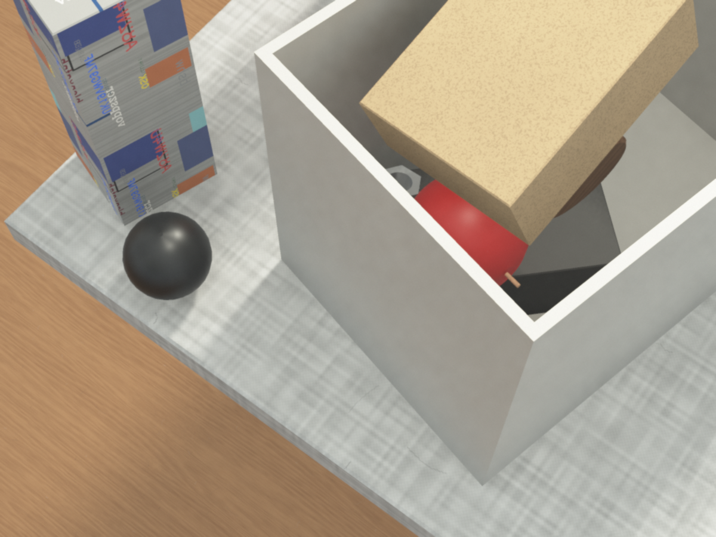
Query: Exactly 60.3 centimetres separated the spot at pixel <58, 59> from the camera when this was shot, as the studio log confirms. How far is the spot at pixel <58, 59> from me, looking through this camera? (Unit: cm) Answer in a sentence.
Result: It's 60.3 centimetres, as stated.
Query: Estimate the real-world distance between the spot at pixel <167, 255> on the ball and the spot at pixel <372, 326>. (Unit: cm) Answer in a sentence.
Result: It comes to 13.5 centimetres.
